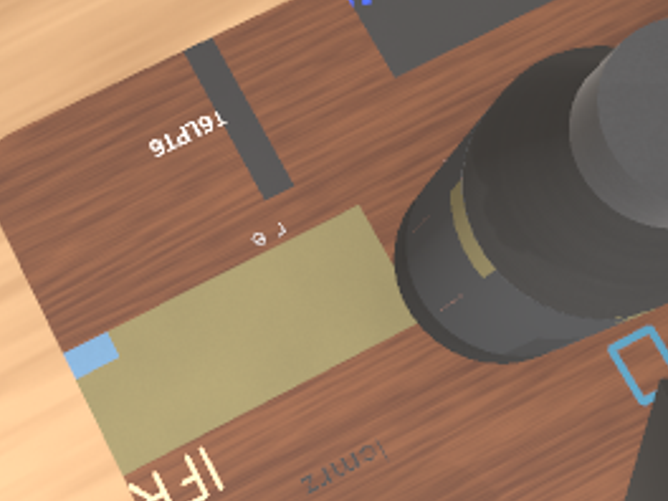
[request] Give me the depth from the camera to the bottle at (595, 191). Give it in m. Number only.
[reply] 0.199
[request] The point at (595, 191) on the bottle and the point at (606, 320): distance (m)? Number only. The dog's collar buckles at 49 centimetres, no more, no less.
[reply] 0.039
